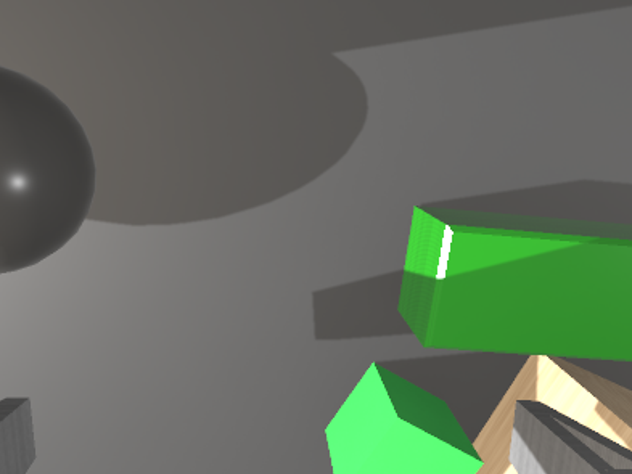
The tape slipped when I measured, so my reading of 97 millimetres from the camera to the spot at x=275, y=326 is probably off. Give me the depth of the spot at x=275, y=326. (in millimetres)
around 131 millimetres

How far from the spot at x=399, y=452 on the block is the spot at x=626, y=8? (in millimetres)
around 120 millimetres

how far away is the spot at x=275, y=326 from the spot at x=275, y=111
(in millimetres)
around 58 millimetres

